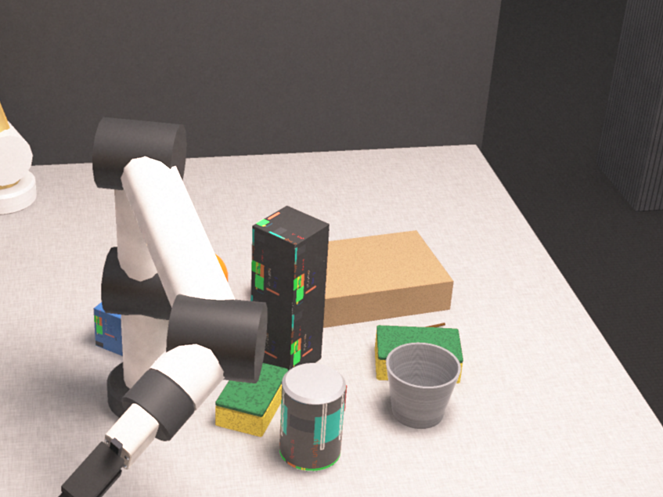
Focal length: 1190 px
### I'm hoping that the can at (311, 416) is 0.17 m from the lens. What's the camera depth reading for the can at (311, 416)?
Its depth is about 1.35 m.

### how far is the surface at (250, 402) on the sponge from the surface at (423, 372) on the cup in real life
It comes to 0.23 m.

